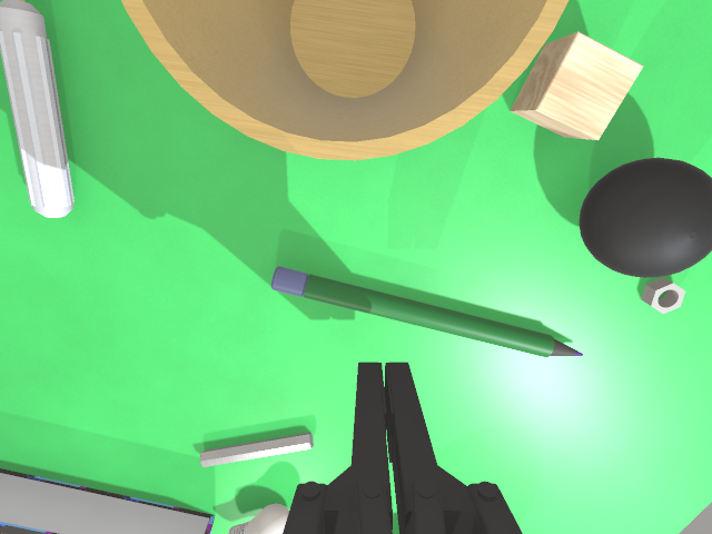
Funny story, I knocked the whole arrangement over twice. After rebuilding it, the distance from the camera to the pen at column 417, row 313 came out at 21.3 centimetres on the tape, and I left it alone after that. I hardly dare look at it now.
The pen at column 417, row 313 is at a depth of 21.3 centimetres.
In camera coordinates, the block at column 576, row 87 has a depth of 15.8 centimetres.
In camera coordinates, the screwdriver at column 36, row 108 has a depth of 17.6 centimetres.
